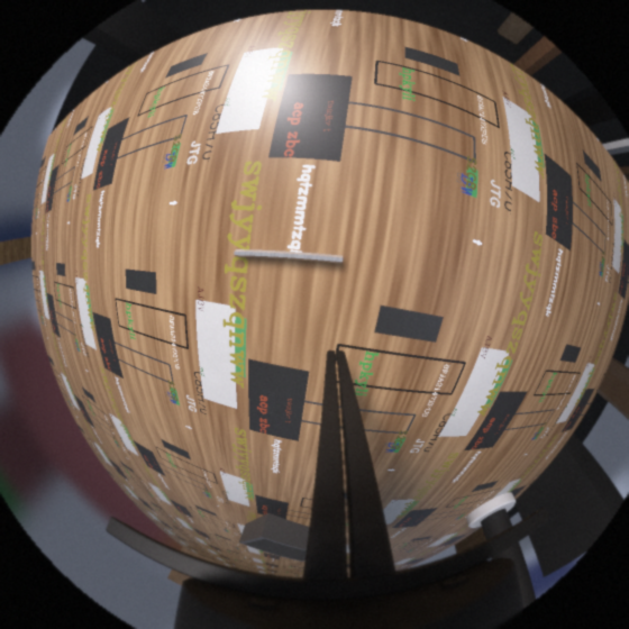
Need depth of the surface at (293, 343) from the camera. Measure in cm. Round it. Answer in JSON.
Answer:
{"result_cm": 14}
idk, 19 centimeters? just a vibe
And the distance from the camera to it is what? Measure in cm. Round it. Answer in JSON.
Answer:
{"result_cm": 14}
